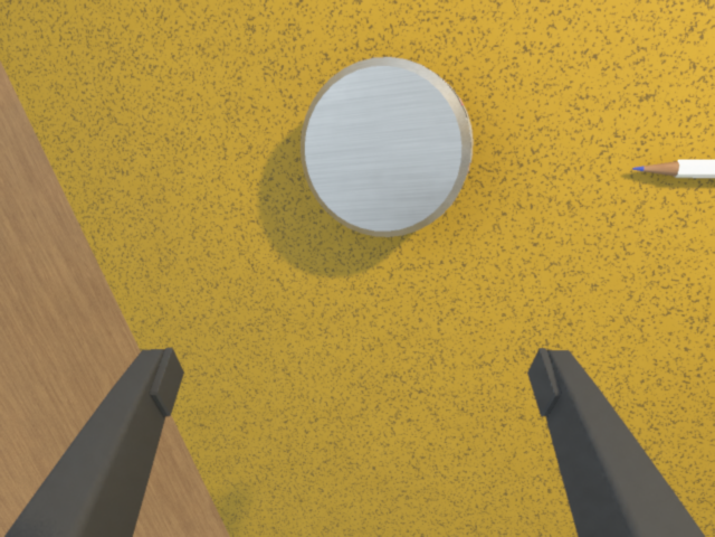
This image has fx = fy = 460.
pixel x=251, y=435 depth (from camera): 345 millimetres
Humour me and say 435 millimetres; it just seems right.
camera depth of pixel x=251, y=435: 345 millimetres
